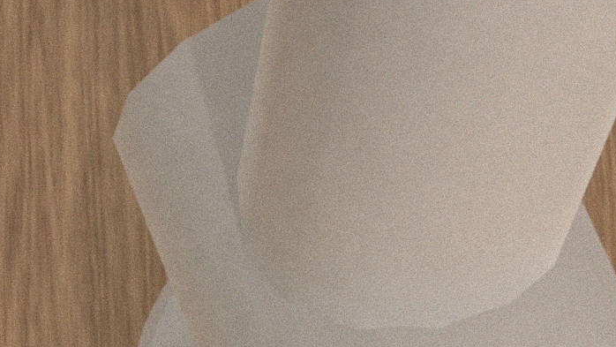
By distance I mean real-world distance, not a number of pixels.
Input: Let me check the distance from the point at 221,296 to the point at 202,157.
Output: Around 3.3 cm
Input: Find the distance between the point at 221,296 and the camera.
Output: Around 71.9 cm
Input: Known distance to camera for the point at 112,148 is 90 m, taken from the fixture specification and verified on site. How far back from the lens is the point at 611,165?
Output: Around 90 cm
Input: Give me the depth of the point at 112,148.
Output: It looks closer to 90.1 cm, so I'd double-check that 90 m.
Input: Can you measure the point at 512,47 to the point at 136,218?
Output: Around 33.2 cm
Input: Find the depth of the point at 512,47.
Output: Around 57.4 cm
